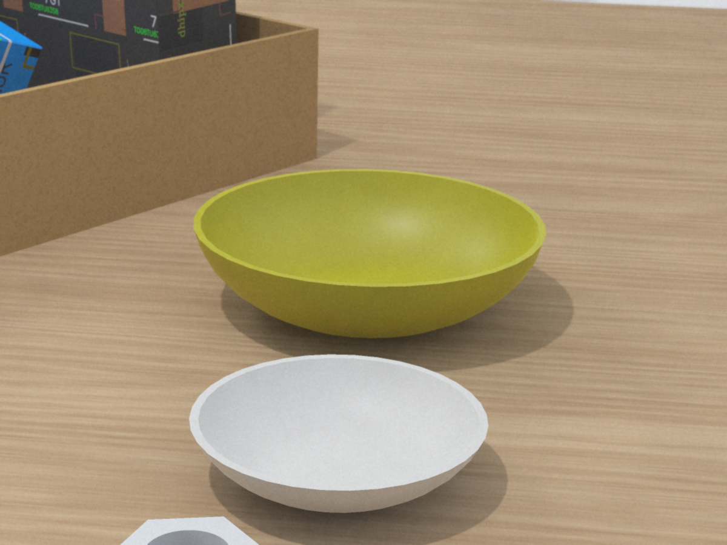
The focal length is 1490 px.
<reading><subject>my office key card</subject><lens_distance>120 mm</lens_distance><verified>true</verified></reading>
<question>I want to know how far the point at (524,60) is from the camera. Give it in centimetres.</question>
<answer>109.2 centimetres</answer>
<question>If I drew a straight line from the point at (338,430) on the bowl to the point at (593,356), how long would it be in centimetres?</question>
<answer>12.9 centimetres</answer>
